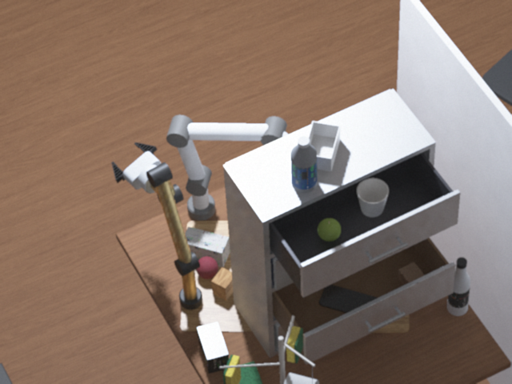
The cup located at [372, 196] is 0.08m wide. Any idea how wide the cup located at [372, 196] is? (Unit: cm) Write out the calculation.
Real span ≈ 8.0 cm (as stated)
So the width is 8.0 cm.
